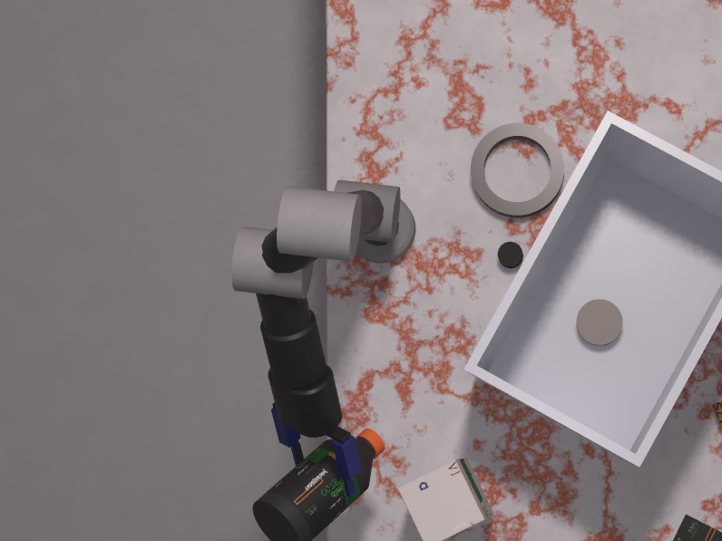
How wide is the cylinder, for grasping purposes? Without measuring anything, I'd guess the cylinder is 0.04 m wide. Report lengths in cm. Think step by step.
Depth ~ 196.7 cm
Opposite edges: (578, 312), (620, 333)
Size in pixels = sqrt((620 - 578)**2 + (333 - 312)**2) = 47 px
Focal length ~ 1770 px
Real size = depth * size in pixels / focal length = 196.7 * 47 / 1770 = 5.2 cm
